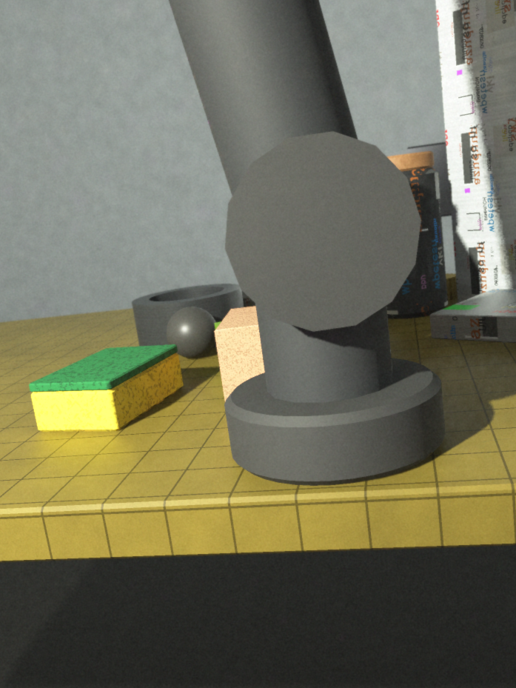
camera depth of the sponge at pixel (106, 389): 464 mm
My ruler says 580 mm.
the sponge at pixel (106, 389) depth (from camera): 580 mm
